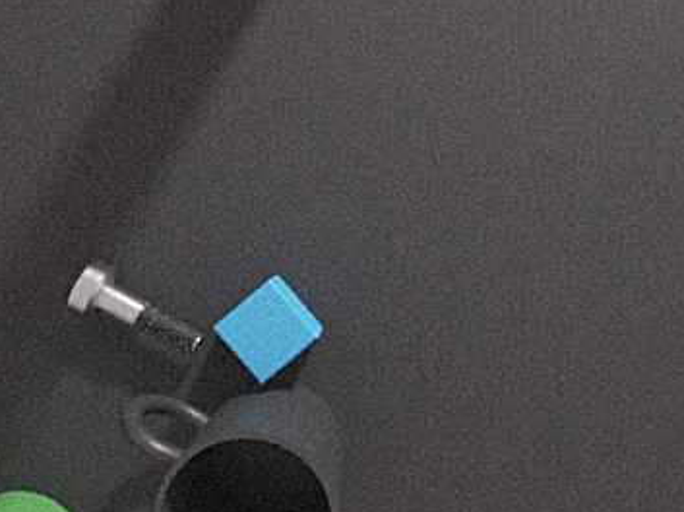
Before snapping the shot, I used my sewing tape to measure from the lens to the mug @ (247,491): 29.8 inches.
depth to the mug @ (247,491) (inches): 29.8
